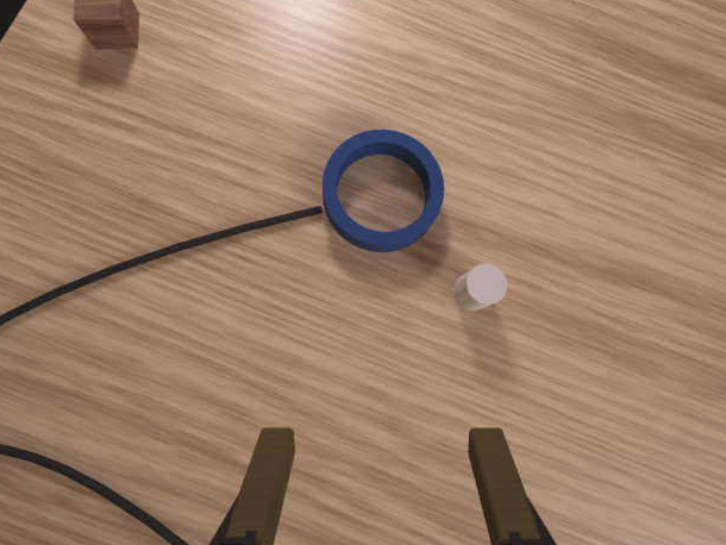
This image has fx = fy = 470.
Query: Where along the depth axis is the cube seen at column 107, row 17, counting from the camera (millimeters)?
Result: approx. 380 mm
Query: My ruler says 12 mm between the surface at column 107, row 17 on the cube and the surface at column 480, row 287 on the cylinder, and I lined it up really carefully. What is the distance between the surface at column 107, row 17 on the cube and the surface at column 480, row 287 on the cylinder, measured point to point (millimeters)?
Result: Roughly 364 mm. The 12 mm figure must have the wrong number or unit.
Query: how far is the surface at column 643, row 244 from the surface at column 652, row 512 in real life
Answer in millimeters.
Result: approx. 216 mm
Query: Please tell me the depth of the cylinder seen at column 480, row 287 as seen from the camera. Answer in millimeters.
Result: approx. 351 mm
